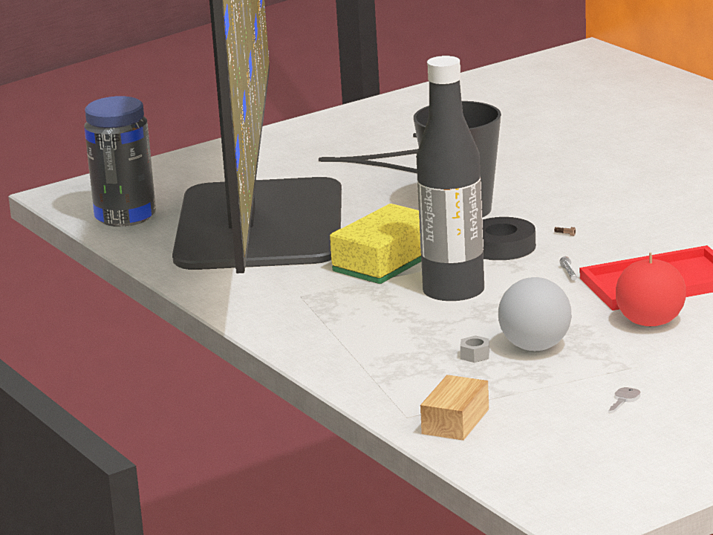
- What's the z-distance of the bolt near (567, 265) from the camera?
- 7.3 ft
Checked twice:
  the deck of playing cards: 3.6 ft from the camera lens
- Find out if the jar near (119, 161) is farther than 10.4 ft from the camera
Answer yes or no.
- no
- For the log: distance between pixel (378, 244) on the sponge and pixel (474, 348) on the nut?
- 0.7 ft
